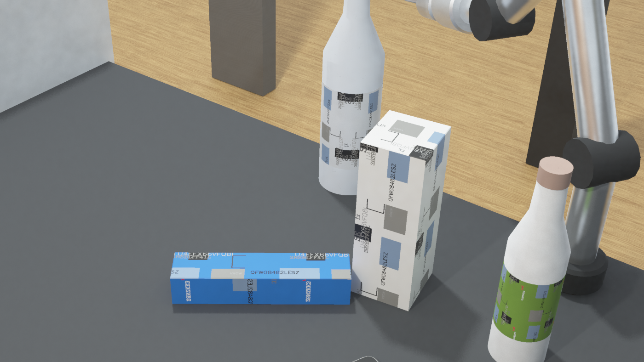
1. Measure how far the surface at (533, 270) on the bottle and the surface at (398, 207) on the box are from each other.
15.2 cm.
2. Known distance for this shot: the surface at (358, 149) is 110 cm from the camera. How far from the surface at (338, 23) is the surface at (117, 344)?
44.6 cm.
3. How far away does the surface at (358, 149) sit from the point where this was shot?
110 cm.
